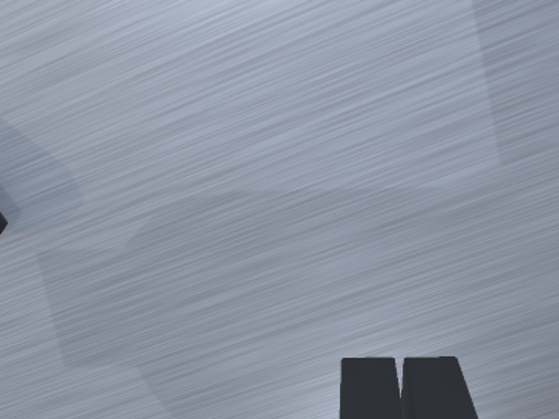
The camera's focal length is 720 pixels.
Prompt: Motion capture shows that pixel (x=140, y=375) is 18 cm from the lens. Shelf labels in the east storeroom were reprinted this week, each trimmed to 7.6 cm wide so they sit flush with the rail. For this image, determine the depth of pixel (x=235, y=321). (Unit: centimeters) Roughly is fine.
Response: approx. 17 cm

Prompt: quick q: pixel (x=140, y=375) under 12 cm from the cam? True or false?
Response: false

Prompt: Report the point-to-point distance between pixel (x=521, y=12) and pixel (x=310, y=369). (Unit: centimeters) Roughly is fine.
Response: approx. 10 cm

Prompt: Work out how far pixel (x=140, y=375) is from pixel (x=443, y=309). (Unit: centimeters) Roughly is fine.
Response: approx. 8 cm

